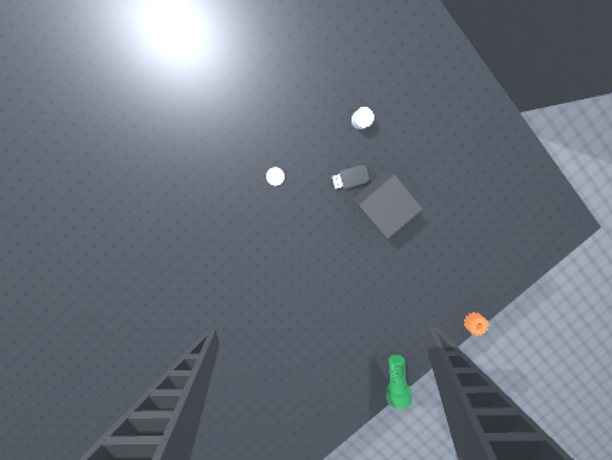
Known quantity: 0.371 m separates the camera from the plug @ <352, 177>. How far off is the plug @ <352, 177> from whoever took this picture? 0.371 m
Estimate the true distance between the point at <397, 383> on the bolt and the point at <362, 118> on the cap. about 0.314 m
